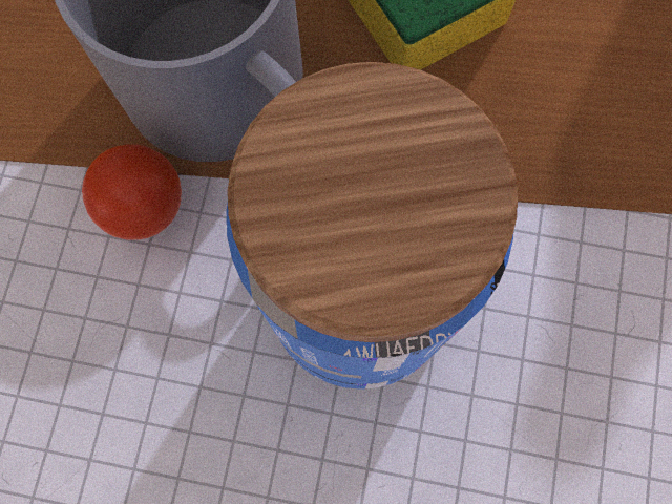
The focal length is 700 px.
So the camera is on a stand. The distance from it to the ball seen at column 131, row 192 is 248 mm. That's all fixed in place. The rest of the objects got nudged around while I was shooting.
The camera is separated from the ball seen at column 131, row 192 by 248 mm.
